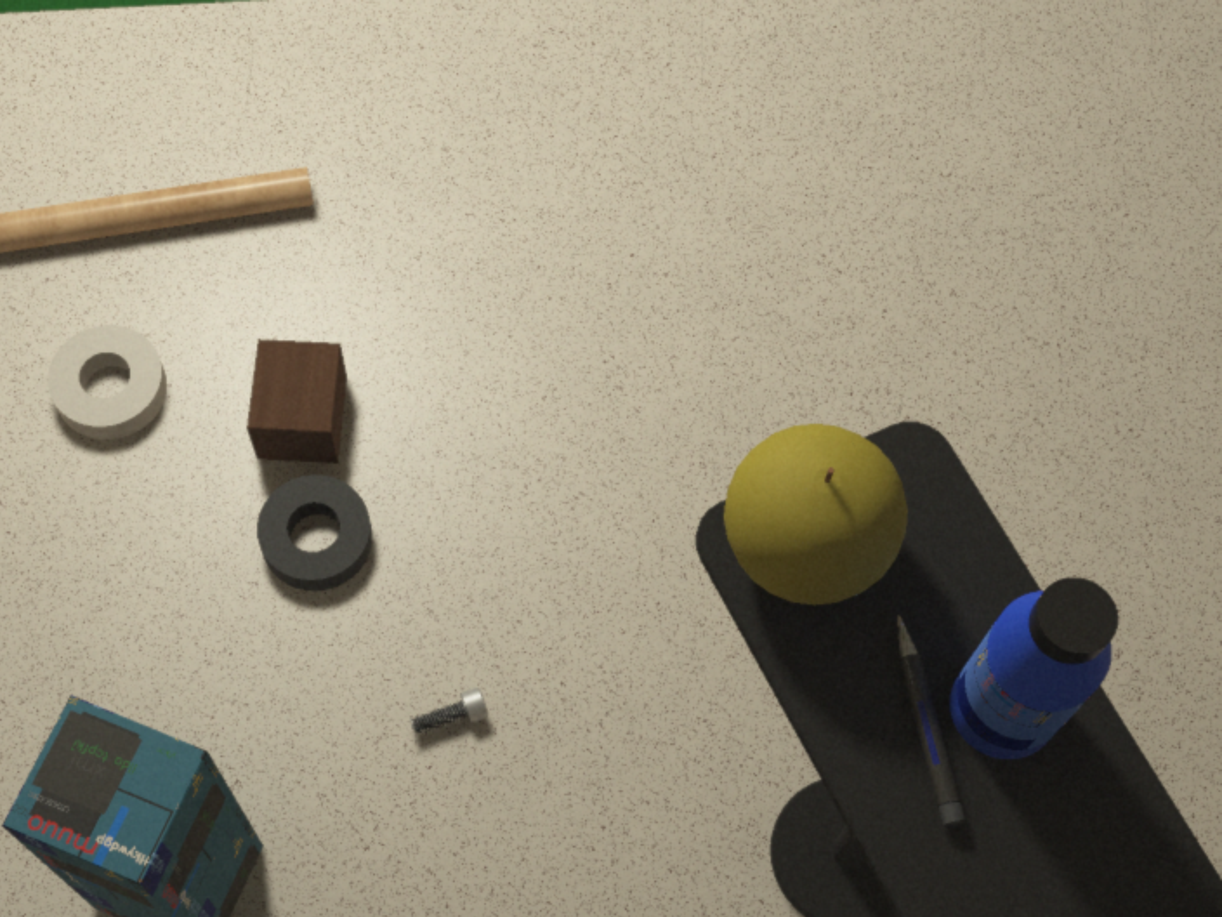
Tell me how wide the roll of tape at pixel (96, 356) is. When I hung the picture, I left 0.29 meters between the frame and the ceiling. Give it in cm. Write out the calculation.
Distance from the camera: about 115.2 cm
Opposite edges: (56, 407), (159, 356)
Size in pixels = sqrt((159 - 56)^2 + (407 - 356)^2) = 115 px
Focal length: about 1860 px
Physical size = distance from the camera * size in pixels / focal length = 115.2 * 115 / 1860 = 7.1 cm
